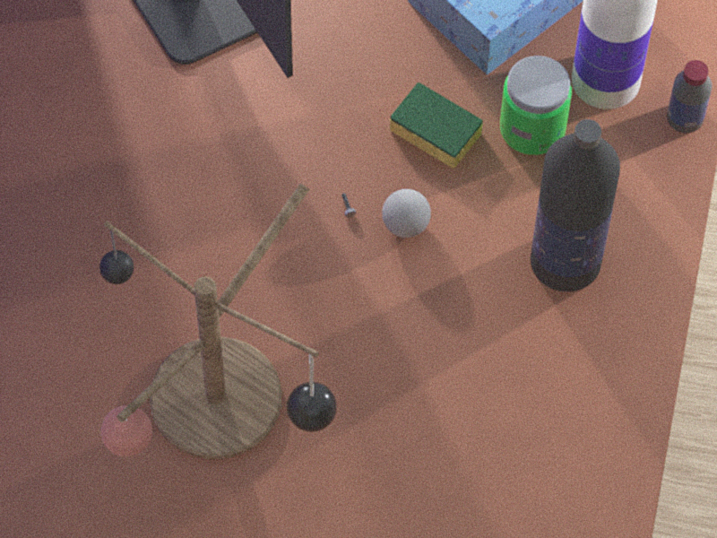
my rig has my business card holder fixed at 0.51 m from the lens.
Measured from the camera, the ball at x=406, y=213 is 3.09 m away.
